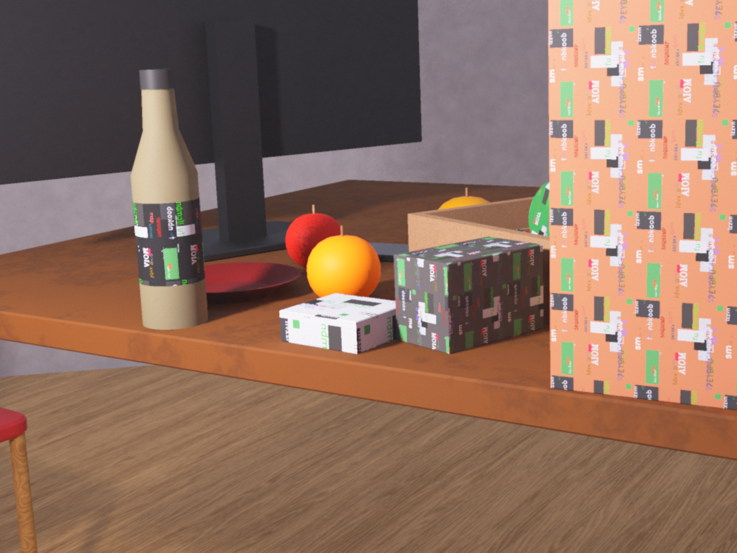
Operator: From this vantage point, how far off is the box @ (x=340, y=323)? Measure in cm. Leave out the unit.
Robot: 90.5
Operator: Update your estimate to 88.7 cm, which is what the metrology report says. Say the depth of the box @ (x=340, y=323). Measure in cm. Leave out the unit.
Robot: 88.7
